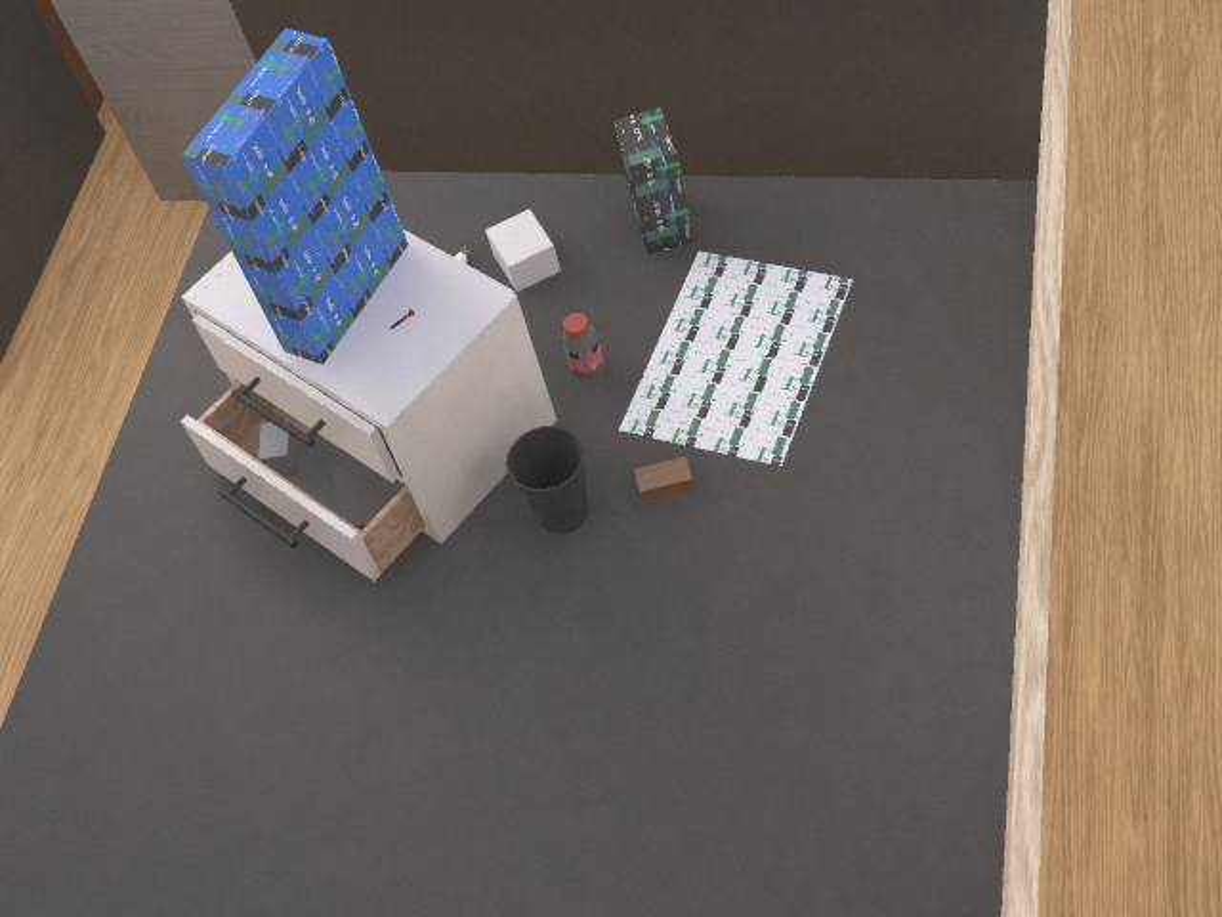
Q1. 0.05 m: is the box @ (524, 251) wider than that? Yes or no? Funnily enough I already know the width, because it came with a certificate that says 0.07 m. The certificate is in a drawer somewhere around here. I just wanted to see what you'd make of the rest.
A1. Yes.

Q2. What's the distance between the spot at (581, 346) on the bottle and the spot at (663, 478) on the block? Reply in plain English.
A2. Taking depth into account, the spot at (581, 346) on the bottle and the spot at (663, 478) on the block are 0.2 m apart.

